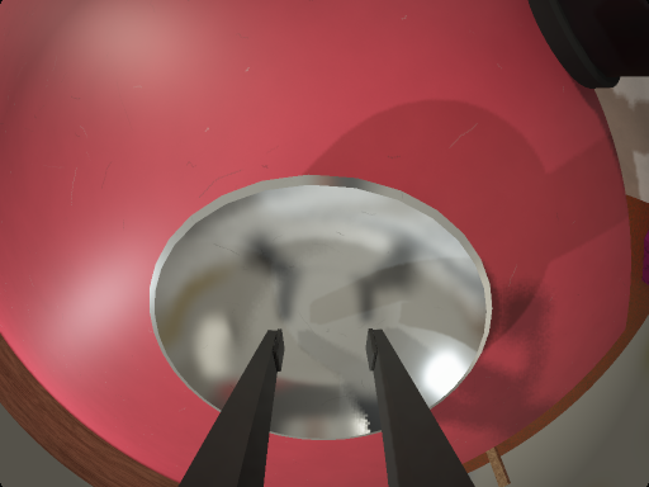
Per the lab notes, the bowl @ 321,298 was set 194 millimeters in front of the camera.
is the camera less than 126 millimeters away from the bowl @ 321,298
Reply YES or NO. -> NO
